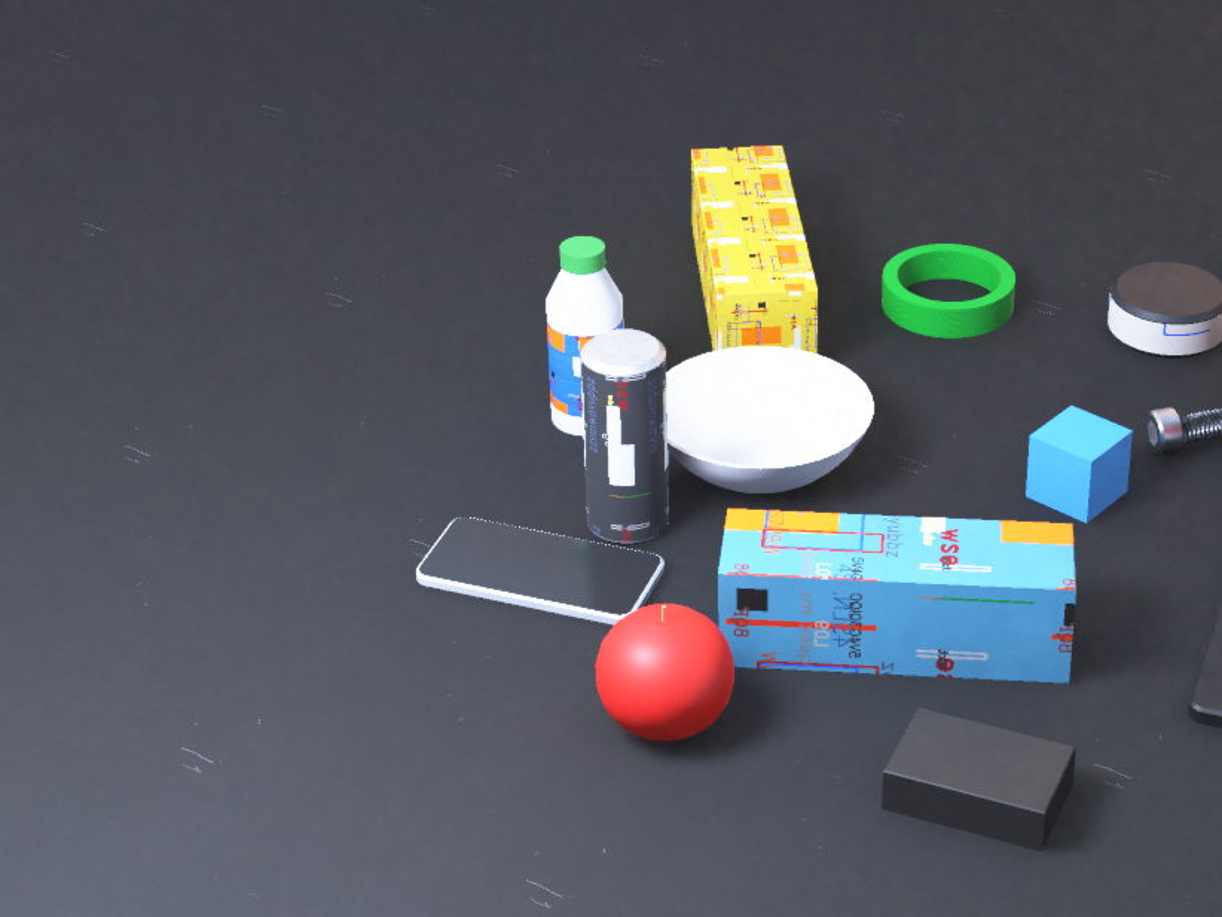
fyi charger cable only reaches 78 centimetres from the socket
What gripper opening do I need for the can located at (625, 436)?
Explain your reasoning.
Depth ≈ 165.6 cm
Endpoints: (584, 437), (666, 435)
Span in pixels = sqrt((666 - 584)^2 + (437 - 435)^2) = 82 px
Focal length ≈ 2650 px
Real span = depth * span in pixels / focal length = 165.6 * 82 / 2650 = 5.1 cm
